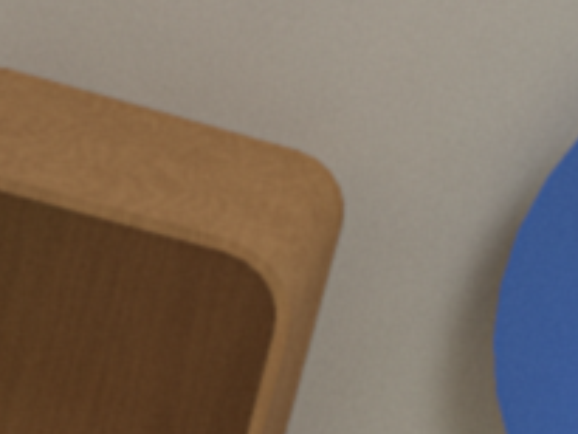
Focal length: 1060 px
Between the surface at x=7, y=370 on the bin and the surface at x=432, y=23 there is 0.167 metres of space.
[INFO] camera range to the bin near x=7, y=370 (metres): 0.351
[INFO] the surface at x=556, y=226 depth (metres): 0.288
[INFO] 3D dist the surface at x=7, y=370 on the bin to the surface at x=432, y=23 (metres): 0.167
